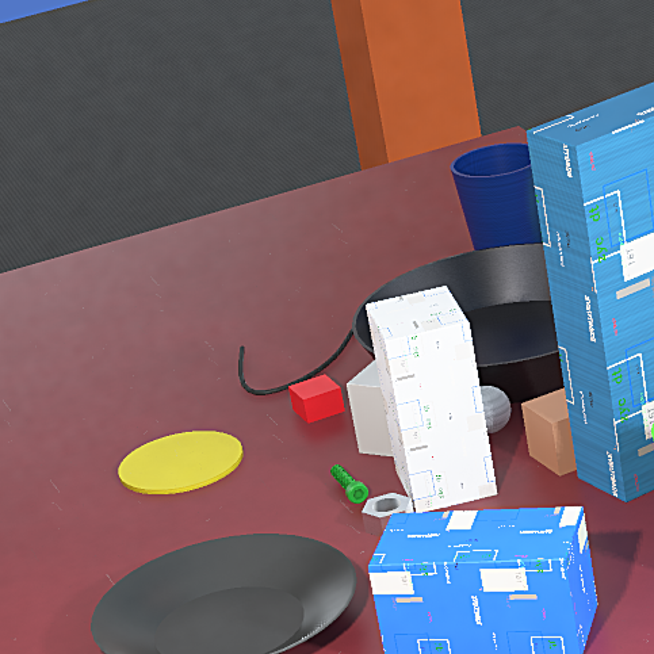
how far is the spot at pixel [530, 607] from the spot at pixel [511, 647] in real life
0.1ft.

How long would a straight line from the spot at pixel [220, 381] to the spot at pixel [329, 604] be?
1.4ft.

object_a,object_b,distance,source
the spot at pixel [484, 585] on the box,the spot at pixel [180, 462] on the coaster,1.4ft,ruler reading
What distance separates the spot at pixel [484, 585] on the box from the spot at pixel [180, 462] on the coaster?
1.4ft.

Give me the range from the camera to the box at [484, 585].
5.2ft.

